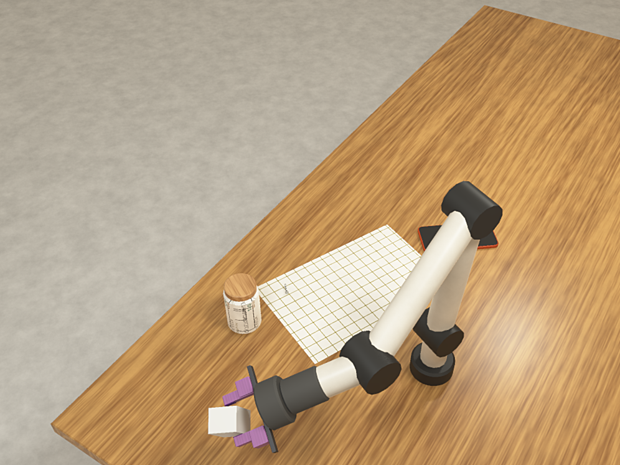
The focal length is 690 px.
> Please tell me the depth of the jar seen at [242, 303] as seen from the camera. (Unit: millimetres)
1214 millimeters
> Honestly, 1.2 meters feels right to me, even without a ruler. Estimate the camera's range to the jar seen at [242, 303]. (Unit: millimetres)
1214 millimeters
